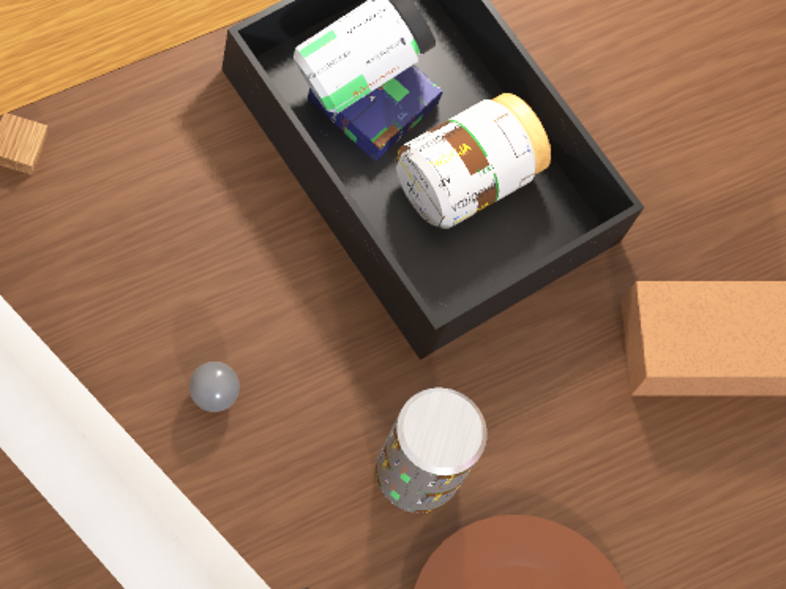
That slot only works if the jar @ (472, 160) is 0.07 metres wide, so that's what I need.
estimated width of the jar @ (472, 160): 0.08 metres.
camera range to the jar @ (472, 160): 1.62 metres.
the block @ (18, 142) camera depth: 1.68 metres.
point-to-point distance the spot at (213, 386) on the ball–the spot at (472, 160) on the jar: 0.27 metres.
